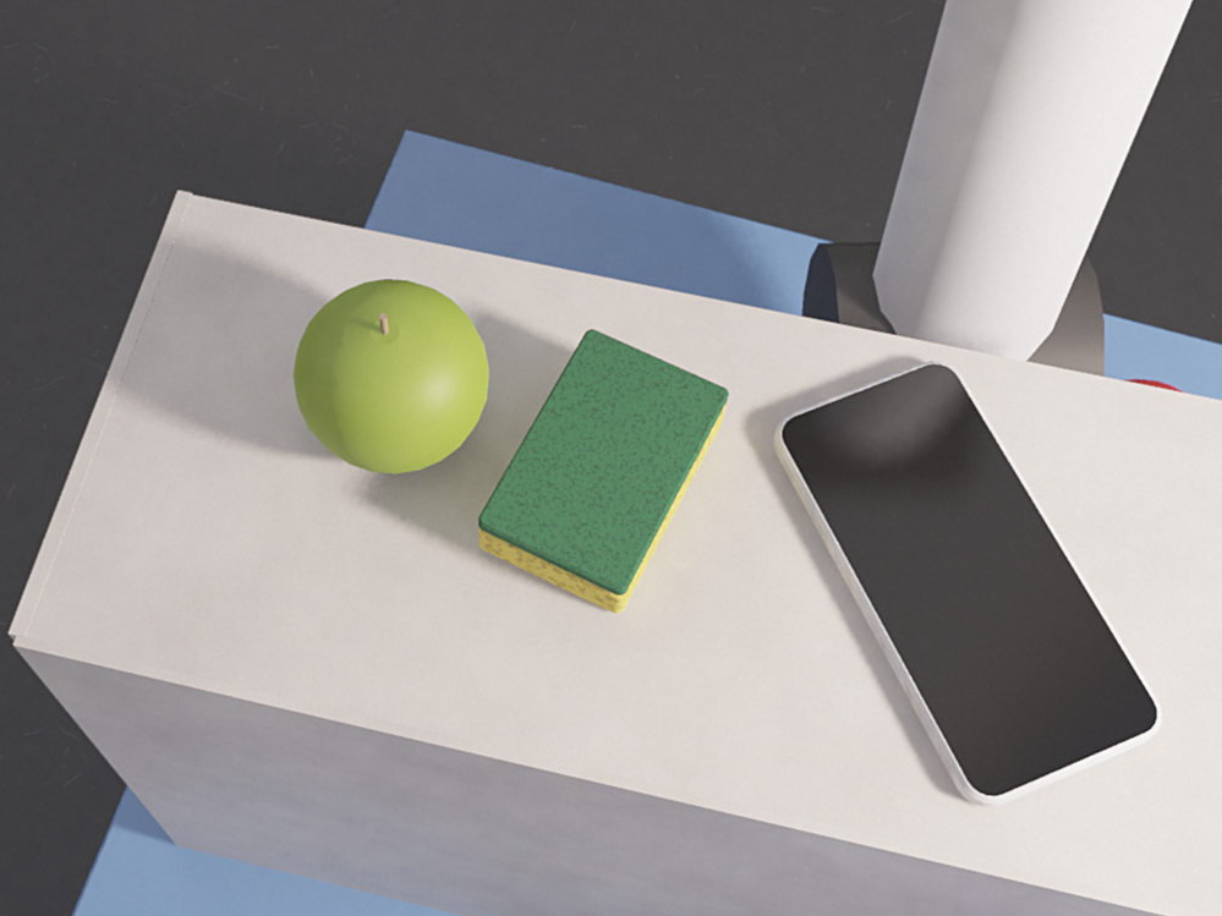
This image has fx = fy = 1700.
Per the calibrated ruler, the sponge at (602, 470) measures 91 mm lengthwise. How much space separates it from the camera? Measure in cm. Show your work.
True size ≈ 9.1 cm (your figure)
Edges: (543, 578), (659, 358)
Size in the image = √((659 - 543)² + (578 - 358)²) = 249 px
Distance from the camera = focal length · true size / size in the image = 1700 · 9.1 / 249 = 62.1 cm
